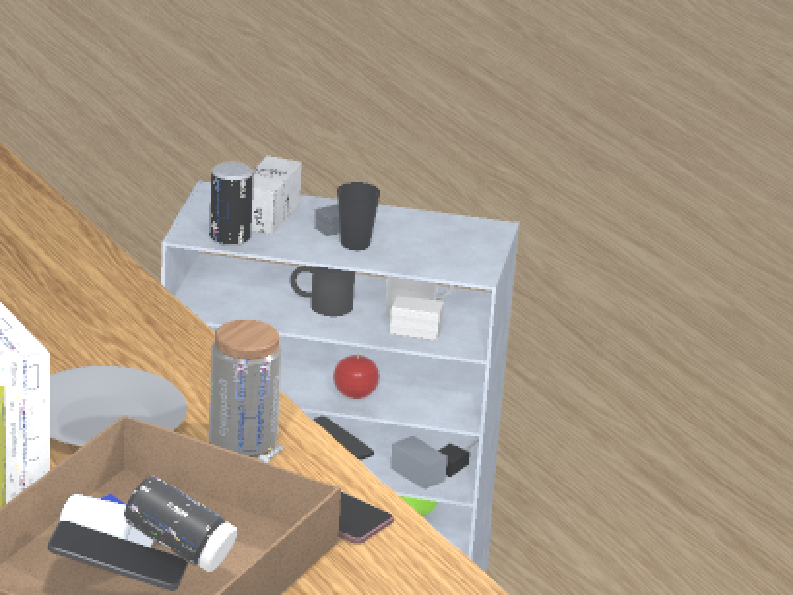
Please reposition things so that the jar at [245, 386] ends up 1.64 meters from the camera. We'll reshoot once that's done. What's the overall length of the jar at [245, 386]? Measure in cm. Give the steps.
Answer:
Distance ≈ 352.1 cm
Edge pixels: (242, 452), (248, 320)
Span in pixels = √((248 − 242)² + (452 − 320)²) = 132 px
Focal length ≈ 2890 px
True span = distance × span in pixels ÷ focal length = 352.1 × 132 ÷ 2890 = 16.1 cm
